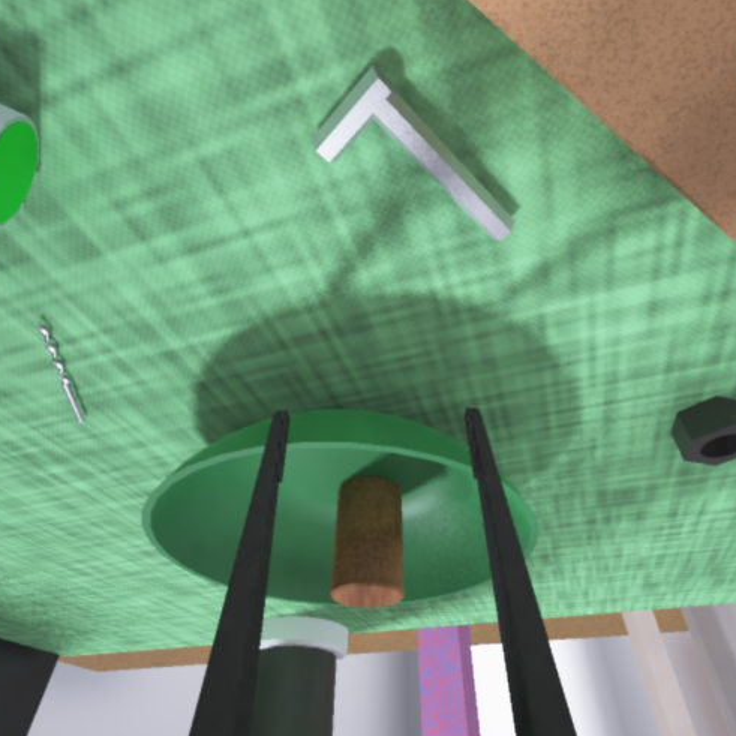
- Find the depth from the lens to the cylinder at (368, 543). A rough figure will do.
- 20 centimeters.
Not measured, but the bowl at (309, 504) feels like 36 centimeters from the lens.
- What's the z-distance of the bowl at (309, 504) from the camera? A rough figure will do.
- 24 centimeters.
